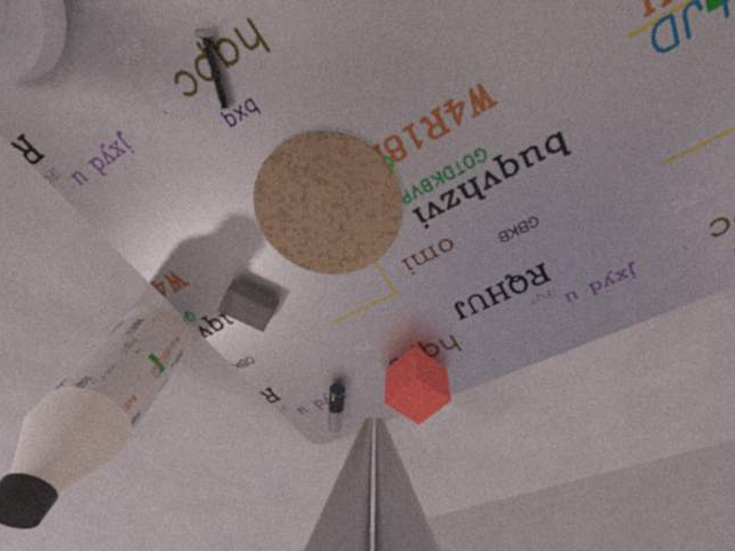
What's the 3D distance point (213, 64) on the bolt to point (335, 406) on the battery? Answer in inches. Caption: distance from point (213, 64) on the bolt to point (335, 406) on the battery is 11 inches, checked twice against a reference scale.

11 inches

